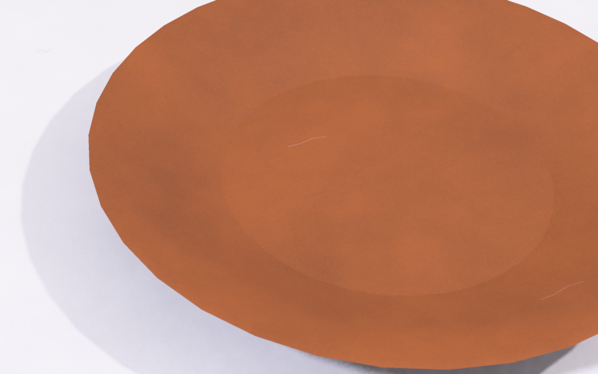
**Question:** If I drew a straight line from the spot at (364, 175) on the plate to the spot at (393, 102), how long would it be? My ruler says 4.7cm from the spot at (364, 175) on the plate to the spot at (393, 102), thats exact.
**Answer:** 4.7cm

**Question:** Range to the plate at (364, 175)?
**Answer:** 38.6cm

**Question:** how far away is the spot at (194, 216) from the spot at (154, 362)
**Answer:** 5.7cm

